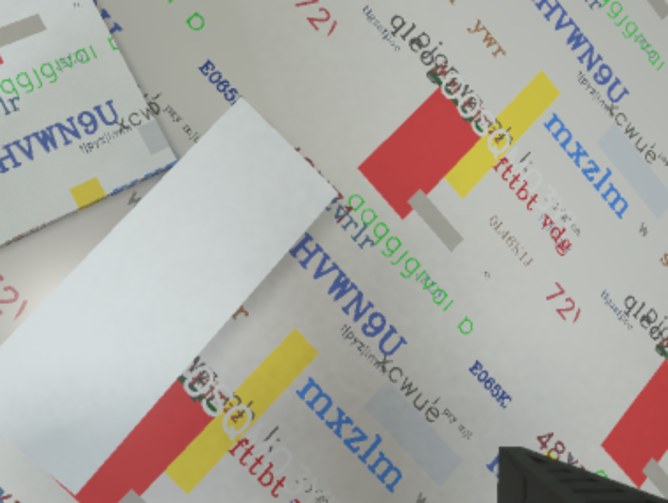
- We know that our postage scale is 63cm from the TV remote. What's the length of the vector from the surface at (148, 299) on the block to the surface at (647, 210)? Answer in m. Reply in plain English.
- That's roughly 0.233 m.
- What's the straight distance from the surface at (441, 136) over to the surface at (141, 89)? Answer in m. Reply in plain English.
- roughly 0.121 m
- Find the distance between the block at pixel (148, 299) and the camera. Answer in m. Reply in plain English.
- Estimated at 0.224 m.
